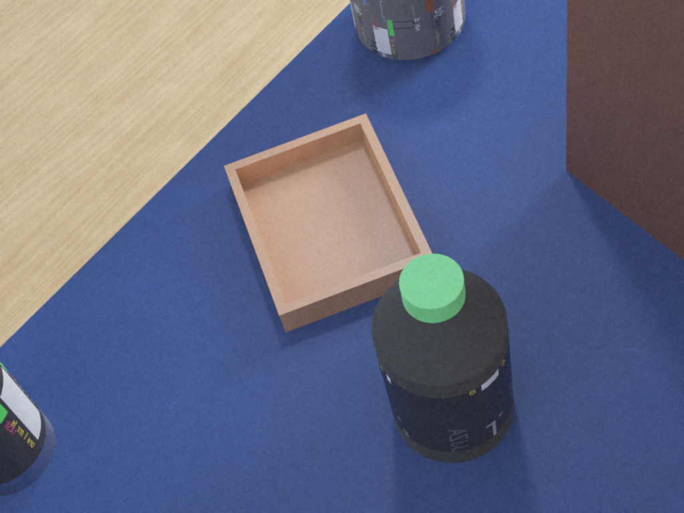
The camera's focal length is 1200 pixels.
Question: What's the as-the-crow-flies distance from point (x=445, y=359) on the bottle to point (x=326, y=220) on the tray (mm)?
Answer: 201 mm

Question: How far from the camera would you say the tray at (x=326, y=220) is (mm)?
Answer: 746 mm

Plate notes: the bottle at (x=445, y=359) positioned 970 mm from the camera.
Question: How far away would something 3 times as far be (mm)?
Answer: 2910 mm

